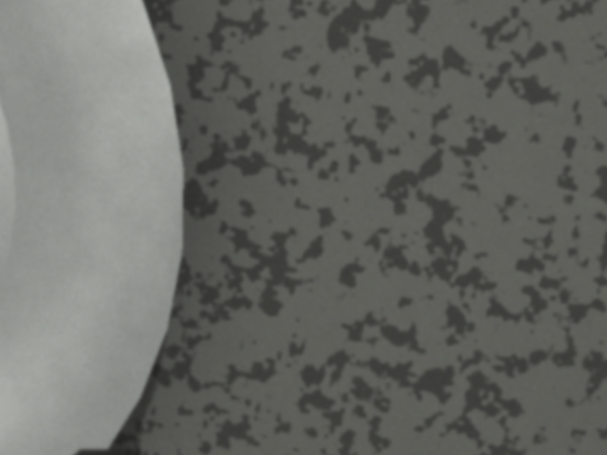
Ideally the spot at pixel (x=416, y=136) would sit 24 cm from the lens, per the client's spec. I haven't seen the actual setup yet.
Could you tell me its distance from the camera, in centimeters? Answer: 23.6 cm.
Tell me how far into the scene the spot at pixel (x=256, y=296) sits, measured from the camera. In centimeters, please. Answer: 25.3 cm.
